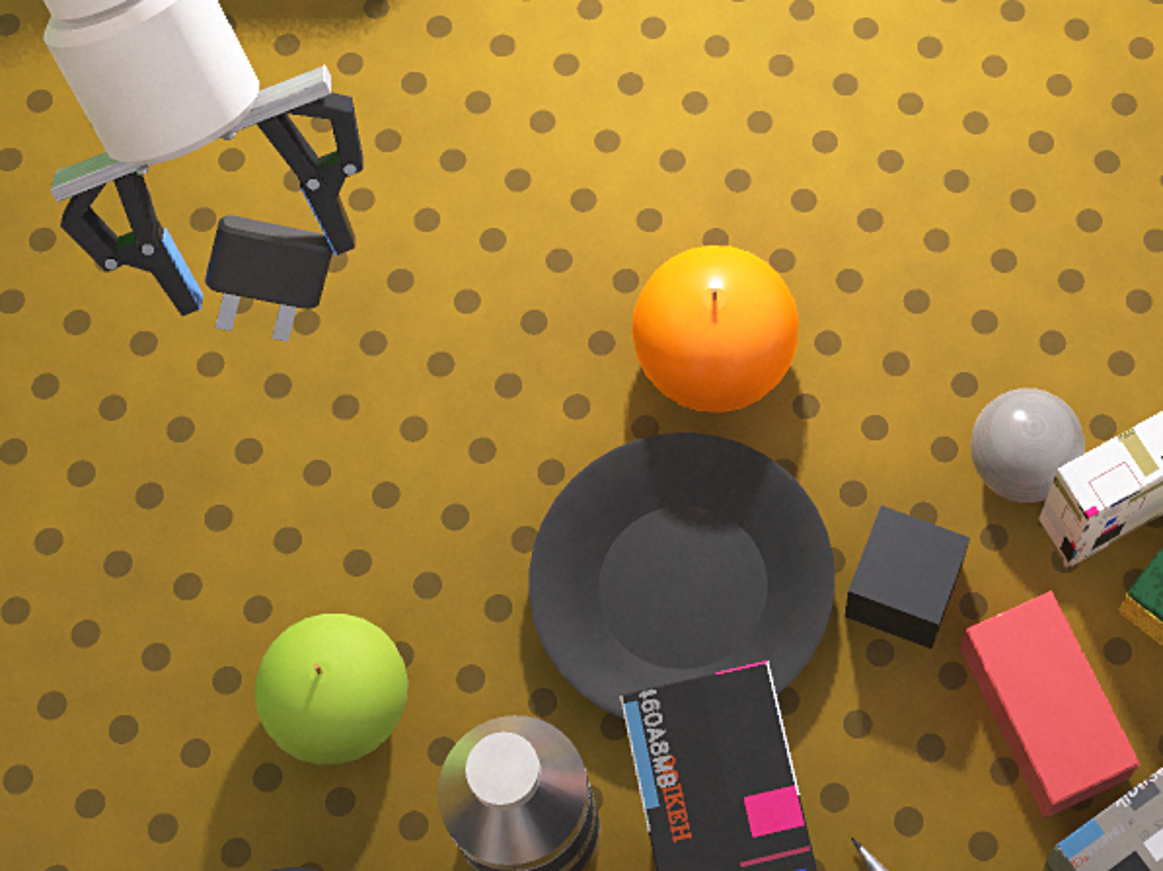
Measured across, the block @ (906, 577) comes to 0.05m.
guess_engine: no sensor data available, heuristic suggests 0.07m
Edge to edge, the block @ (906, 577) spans 0.05m.
